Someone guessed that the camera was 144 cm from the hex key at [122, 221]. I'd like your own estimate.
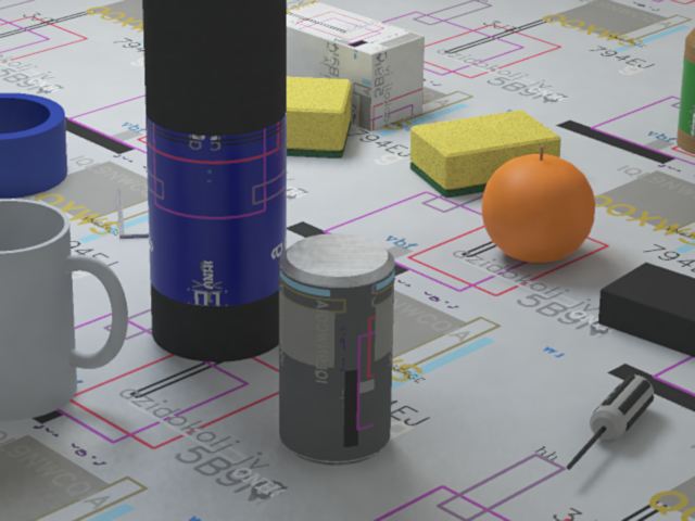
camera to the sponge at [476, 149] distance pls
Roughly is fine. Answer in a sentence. The sponge at [476, 149] is at a depth of 158 cm.
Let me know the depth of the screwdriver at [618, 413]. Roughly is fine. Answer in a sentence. The range from the camera to the screwdriver at [618, 413] is 125 cm.
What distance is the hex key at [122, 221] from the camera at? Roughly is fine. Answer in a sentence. Seen from the camera, the hex key at [122, 221] lies at a depth of 153 cm.
